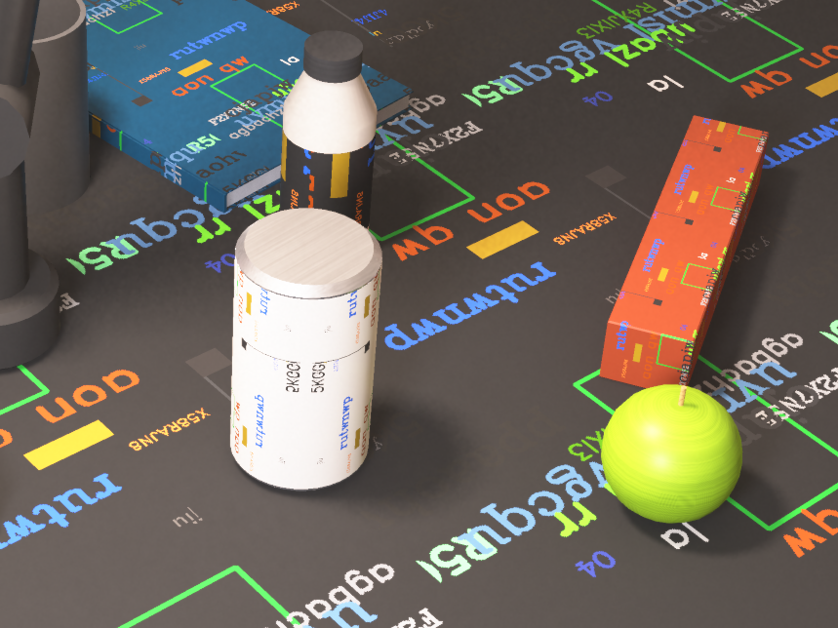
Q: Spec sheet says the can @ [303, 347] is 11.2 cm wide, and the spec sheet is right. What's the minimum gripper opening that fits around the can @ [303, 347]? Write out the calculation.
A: Physical size = 11.2 cm (as stated)
So the width is 11.2 cm.
